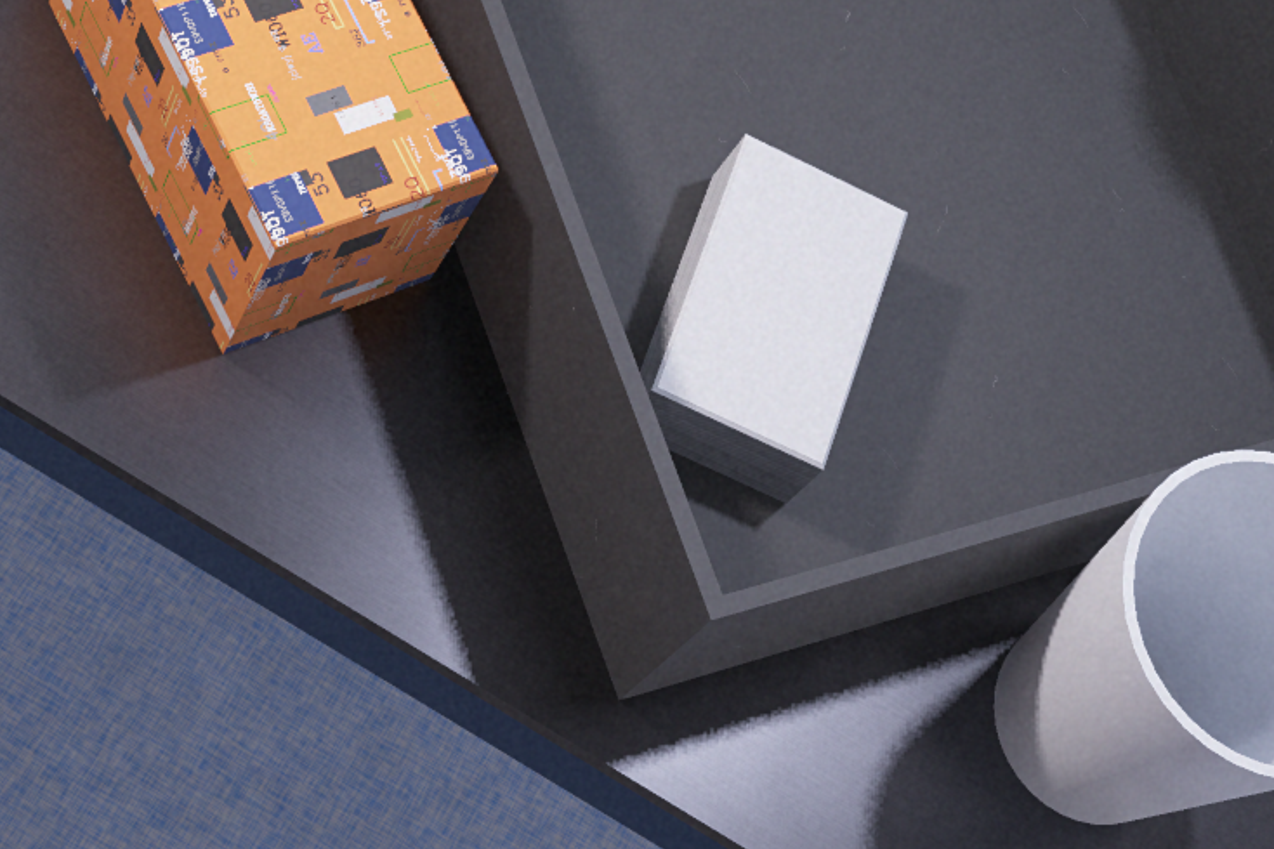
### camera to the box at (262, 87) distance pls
0.714 m.

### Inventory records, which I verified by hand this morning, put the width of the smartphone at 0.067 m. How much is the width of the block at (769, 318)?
0.056 m.

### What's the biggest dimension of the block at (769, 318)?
0.093 m.

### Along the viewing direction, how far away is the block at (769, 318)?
0.79 m.

